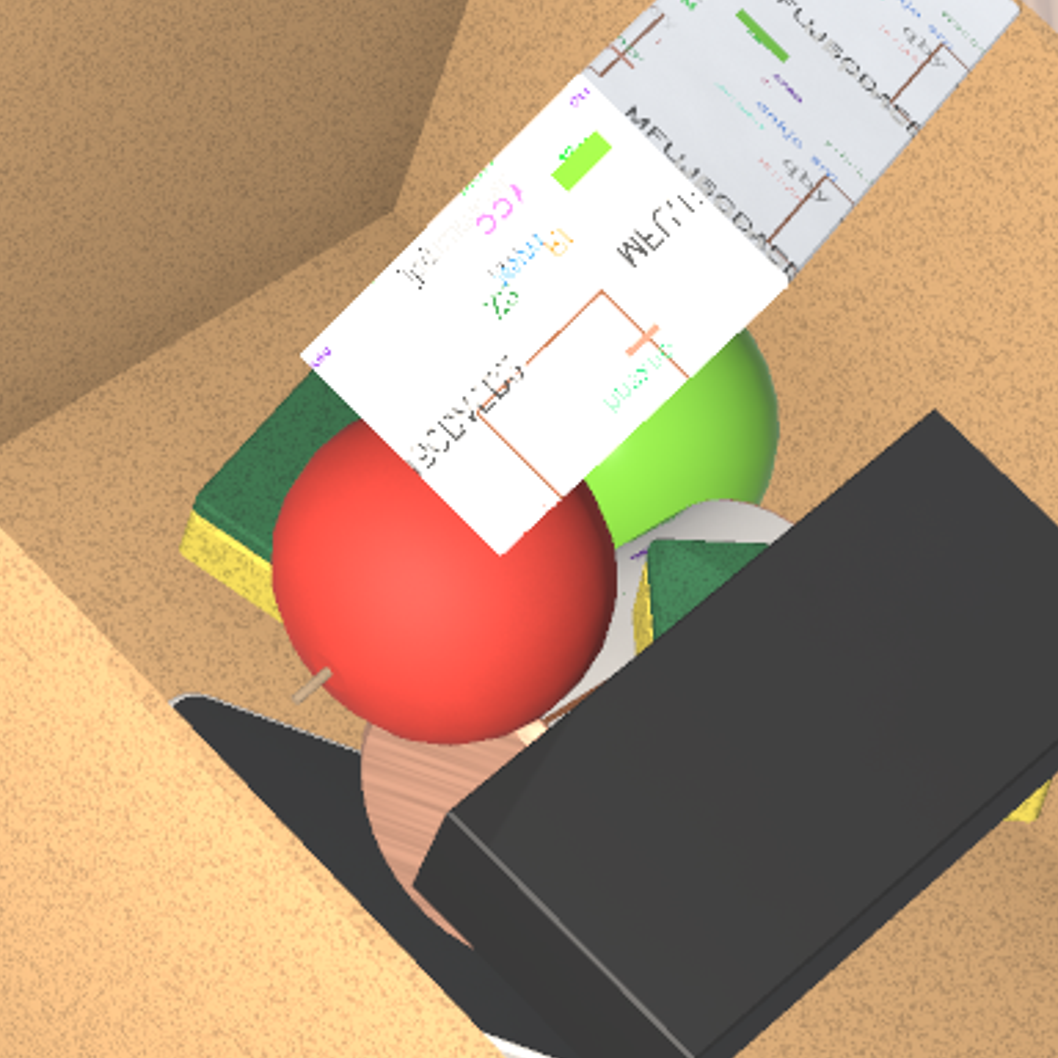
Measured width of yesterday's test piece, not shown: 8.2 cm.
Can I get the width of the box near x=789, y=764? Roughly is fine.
7 cm.
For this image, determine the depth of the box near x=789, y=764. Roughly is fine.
112 cm.
